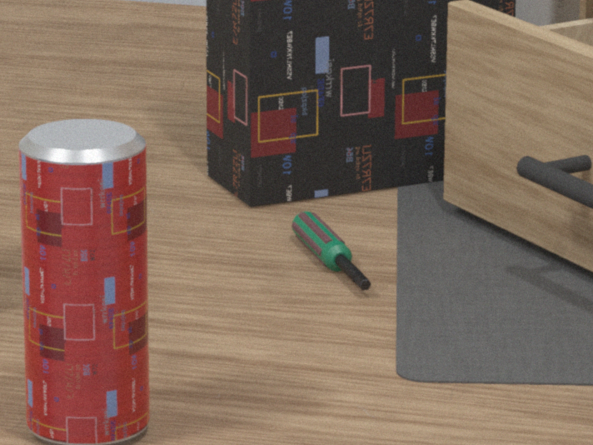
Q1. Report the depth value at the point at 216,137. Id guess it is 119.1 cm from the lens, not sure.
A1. 150.5 cm

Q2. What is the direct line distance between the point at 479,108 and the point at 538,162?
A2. 9.9 cm

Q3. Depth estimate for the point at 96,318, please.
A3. 114.5 cm

